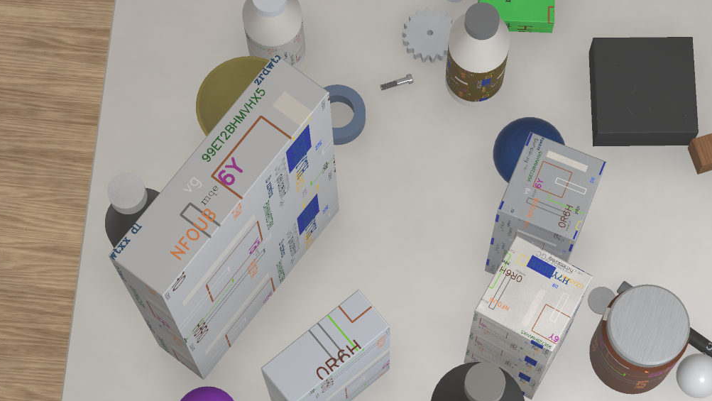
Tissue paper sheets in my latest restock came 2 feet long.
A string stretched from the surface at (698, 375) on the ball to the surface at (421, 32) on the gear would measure 1.4 feet.
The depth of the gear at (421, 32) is 5.8 feet.
